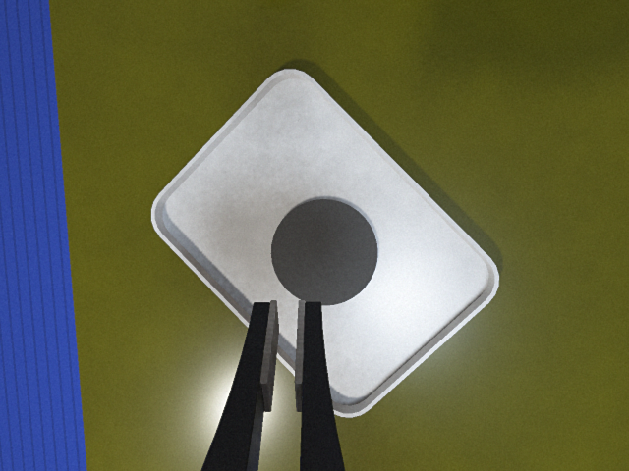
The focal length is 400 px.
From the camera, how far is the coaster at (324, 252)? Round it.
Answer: 0.33 m.
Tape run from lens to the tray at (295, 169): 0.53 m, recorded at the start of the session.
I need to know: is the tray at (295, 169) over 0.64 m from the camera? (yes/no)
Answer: no
